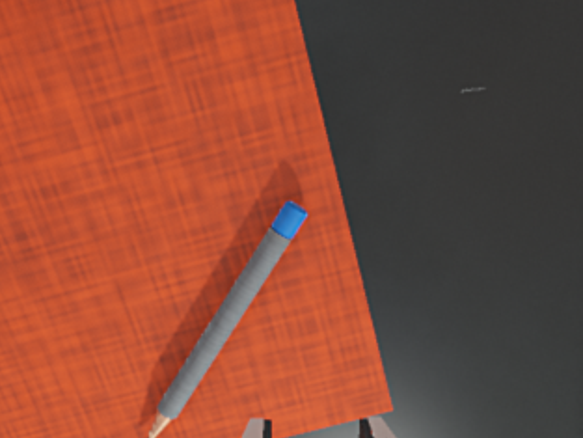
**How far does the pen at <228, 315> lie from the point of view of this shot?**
191 millimetres

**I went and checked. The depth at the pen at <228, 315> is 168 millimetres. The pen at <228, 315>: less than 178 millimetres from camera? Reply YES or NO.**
YES

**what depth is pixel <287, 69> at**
159 millimetres

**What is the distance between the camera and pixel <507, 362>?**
188 millimetres

